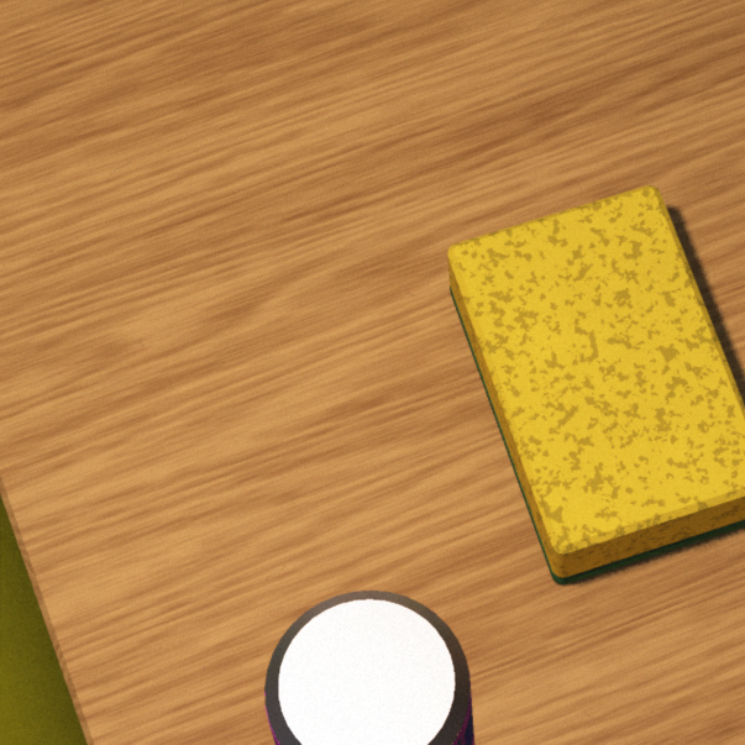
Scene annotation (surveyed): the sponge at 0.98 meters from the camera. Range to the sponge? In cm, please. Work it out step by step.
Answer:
Depth = 98.0 cm (from the question)
No estimate is needed, so the answer is 98.0 cm.
